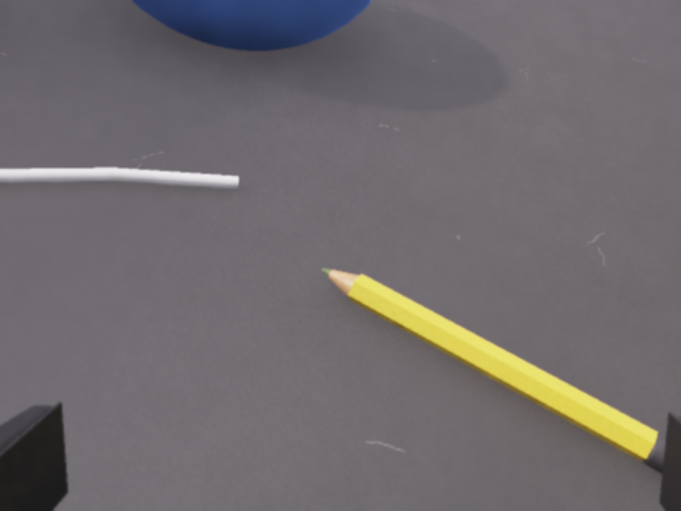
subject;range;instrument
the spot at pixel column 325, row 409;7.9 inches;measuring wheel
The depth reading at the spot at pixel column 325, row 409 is 7.9 inches.
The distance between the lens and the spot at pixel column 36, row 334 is 8.1 inches.
